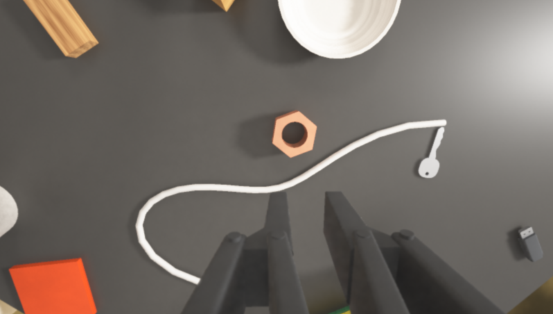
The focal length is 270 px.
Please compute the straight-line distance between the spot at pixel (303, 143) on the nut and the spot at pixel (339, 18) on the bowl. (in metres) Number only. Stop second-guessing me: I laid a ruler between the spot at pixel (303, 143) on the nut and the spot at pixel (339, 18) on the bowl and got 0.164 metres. 0.164
